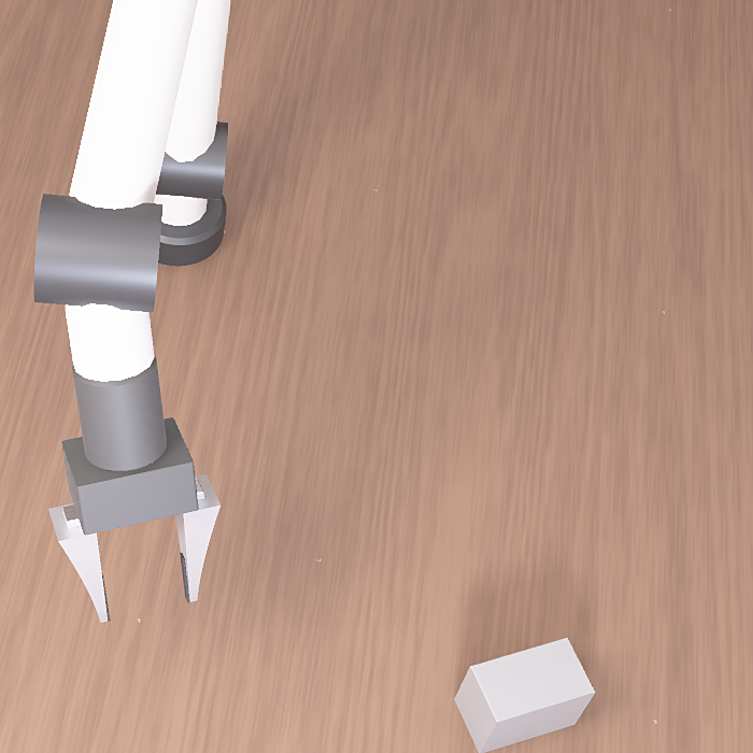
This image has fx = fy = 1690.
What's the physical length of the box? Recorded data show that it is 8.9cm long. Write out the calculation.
Physical span ~ 8.9 cm (from the question)
So the length is 8.9 cm.
